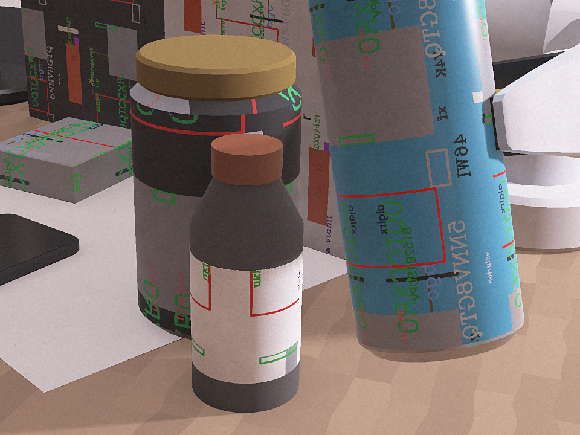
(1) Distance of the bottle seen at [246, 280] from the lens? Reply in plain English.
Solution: About 42 cm from the camera.
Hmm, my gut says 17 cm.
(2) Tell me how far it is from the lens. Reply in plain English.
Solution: 42 cm or so.
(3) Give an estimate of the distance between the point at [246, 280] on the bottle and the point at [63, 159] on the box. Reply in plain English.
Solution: About 29.1 cm apart.
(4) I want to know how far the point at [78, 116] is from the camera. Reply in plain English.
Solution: Around 81.5 cm.
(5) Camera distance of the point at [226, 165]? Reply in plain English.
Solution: Around 41.4 cm.
